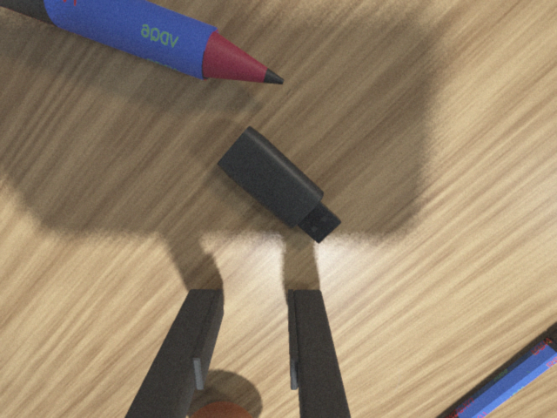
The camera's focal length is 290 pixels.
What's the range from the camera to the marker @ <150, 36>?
8 centimetres

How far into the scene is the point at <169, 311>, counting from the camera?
12.6 centimetres

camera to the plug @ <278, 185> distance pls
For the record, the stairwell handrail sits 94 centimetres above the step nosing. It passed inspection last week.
9.8 centimetres

